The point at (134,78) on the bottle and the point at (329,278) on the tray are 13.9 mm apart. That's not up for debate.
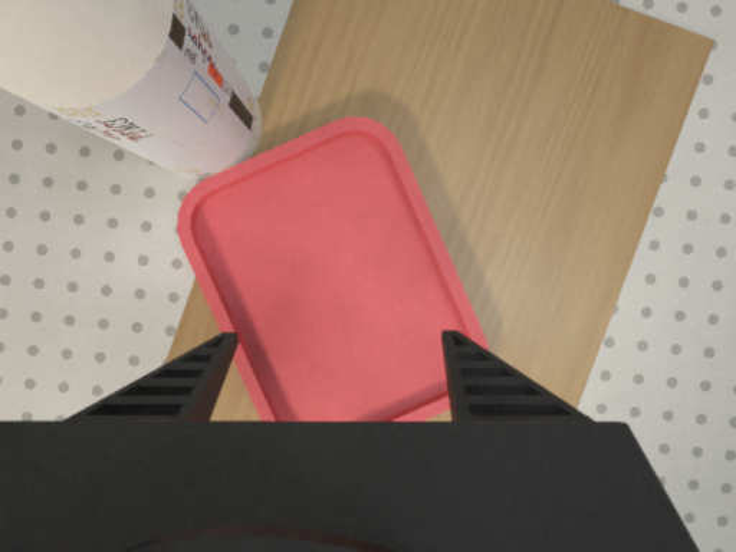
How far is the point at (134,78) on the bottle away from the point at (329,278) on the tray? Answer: I think there's been a mix-up: it looks like 13.9 centimeters, not 13.9 mm.
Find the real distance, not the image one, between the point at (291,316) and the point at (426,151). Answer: It comes to 11.8 centimeters.
